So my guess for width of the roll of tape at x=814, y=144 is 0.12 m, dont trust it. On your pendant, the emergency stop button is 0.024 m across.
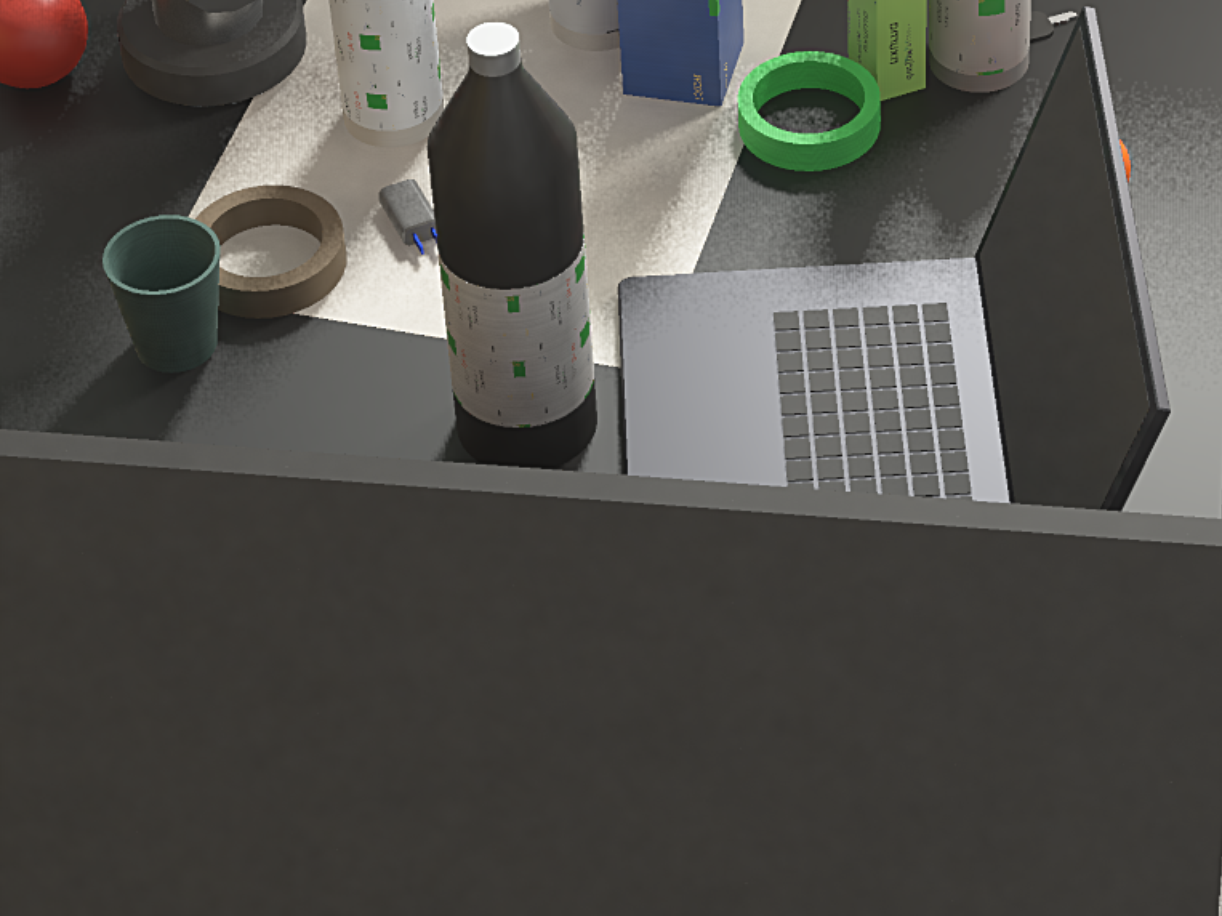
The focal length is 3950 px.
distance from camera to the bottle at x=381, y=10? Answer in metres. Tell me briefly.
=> Estimated at 2.59 m.
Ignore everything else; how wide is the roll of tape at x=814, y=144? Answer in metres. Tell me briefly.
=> roughly 0.09 m
